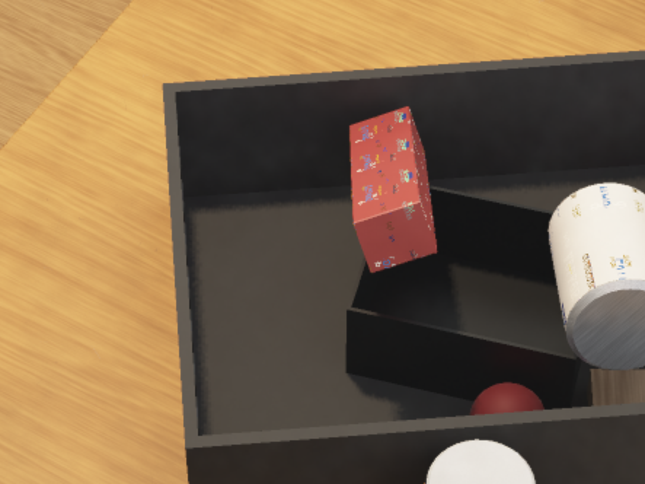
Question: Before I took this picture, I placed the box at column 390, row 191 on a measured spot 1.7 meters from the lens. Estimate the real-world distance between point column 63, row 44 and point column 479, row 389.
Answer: 1.88 meters.

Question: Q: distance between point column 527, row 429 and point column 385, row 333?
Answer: 0.17 meters.

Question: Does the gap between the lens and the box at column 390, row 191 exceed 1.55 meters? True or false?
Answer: True.

